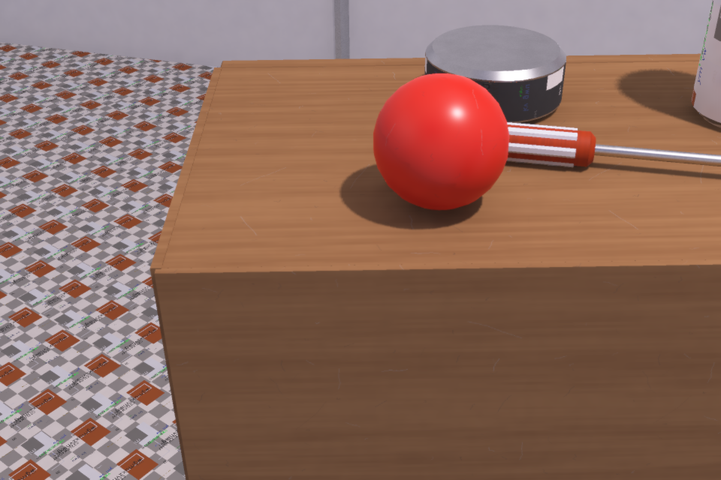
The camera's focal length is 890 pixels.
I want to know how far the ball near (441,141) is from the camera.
40.5 centimeters
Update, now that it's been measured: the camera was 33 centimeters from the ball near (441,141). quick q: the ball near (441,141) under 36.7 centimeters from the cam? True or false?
true
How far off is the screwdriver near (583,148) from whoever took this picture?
38.4 centimeters
